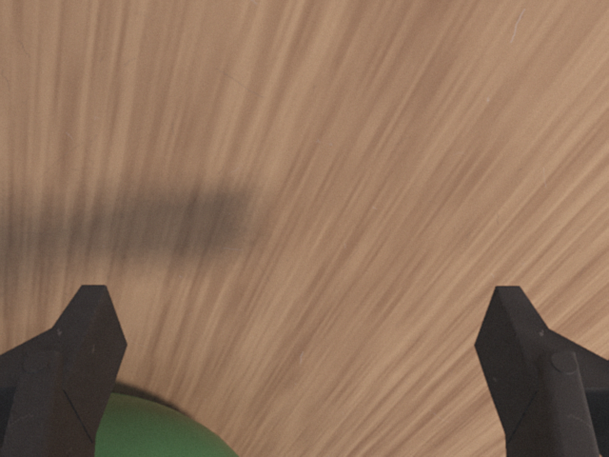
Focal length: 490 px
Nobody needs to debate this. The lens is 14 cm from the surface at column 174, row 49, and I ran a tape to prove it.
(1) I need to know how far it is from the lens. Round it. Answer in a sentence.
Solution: The camera is separated from the surface at column 174, row 49 by 14 cm.
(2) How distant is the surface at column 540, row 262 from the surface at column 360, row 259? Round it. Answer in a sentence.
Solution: Measured in 3D, the distance from the surface at column 360, row 259 to the surface at column 540, row 262 is 7 cm.
